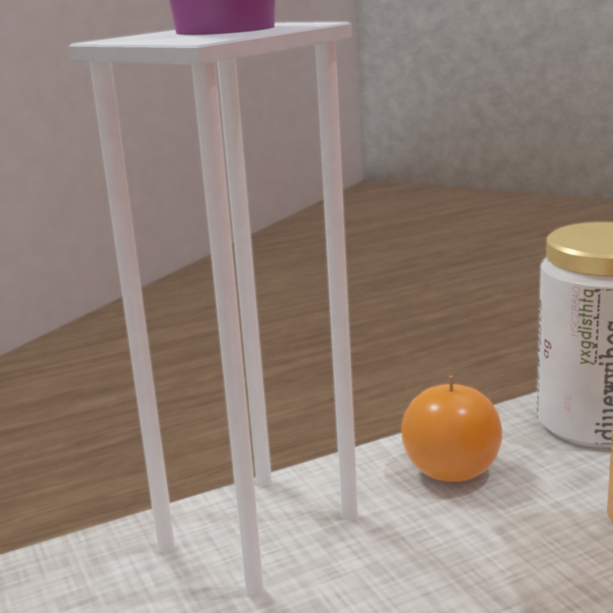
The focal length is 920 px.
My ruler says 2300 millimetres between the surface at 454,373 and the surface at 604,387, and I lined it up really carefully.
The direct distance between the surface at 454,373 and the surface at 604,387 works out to 2300 millimetres.
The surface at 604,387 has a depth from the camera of 759 millimetres.
